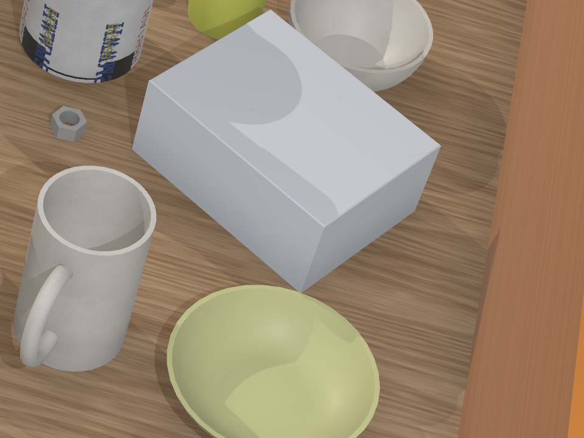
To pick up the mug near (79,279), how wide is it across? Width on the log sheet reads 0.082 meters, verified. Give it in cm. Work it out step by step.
Actual size ≈ 8.2 cm (your figure)
So the width is 8.2 cm.
